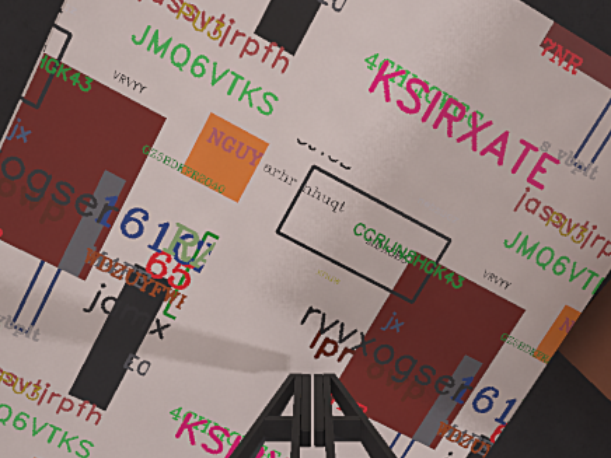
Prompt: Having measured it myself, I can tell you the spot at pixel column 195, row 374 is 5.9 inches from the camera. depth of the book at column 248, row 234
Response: 5.6 inches

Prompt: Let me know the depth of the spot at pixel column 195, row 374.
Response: 5.9 inches

